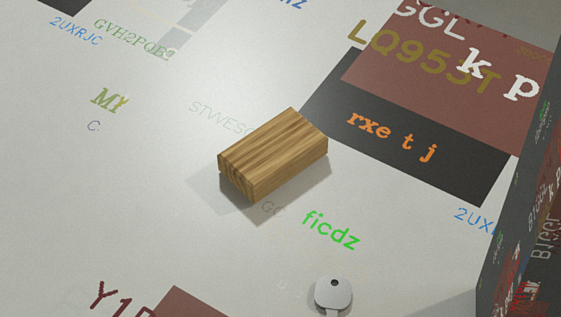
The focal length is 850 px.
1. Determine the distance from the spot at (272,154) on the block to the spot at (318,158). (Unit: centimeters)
About 3 cm.
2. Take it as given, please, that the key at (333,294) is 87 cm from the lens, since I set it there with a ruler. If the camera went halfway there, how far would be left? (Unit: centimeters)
That would be 43.5 cm.
